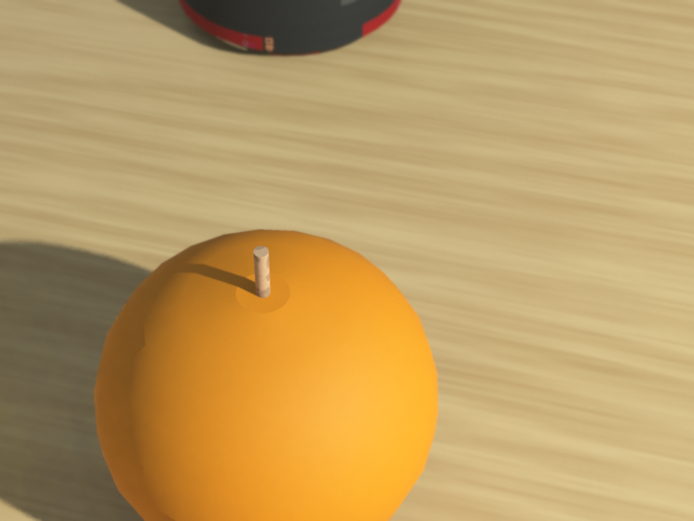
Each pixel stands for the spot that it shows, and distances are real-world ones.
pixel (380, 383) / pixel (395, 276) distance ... 3 inches
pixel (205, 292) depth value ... 7 inches
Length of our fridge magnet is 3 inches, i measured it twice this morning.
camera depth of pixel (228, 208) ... 11 inches
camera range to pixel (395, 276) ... 11 inches
